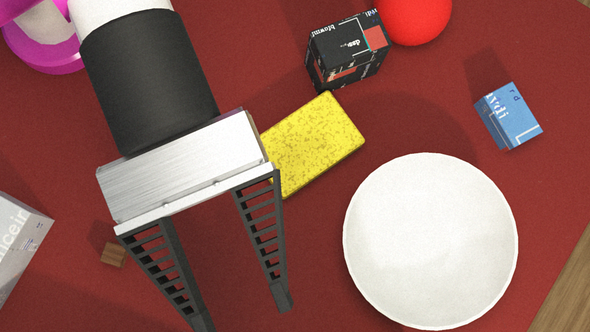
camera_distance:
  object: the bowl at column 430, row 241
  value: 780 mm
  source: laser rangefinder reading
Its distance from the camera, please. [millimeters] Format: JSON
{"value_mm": 780}

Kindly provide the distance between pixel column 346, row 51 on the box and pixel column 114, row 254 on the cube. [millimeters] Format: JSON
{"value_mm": 337}

